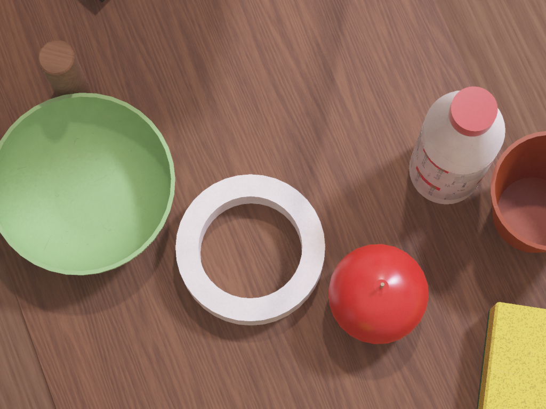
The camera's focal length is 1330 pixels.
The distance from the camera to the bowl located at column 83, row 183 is 39.4 inches.
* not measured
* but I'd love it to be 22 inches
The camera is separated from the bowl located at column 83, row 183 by 39.4 inches.
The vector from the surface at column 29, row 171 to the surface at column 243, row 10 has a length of 8.2 inches.
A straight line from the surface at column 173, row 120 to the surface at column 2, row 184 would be 5.4 inches long.
